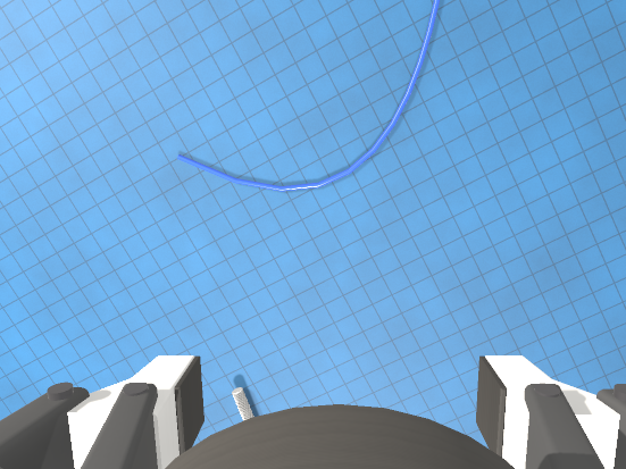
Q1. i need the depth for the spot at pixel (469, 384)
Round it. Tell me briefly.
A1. It's about 33 cm away.

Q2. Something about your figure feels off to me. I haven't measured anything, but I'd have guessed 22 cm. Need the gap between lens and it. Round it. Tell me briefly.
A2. Roughly 33 cm.

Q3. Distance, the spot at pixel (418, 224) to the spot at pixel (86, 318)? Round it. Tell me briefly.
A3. ~23 cm

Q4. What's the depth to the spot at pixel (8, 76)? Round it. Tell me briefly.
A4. Looks like 31 cm.

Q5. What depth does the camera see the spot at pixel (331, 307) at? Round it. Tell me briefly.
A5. Maybe 32 cm.

